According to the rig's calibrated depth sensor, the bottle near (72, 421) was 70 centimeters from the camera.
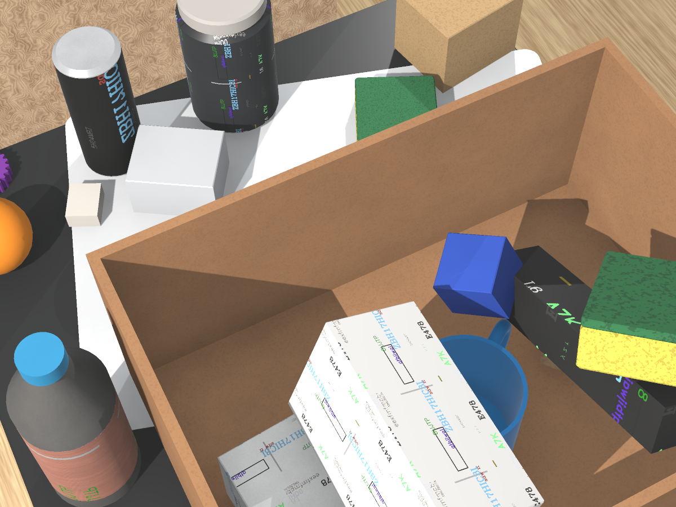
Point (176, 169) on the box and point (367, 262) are 17.2 centimeters apart.
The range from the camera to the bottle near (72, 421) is 70 centimeters.
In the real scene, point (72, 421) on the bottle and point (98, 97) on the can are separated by 28.4 centimeters, point to point.
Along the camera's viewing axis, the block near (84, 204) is 92.8 centimeters out.
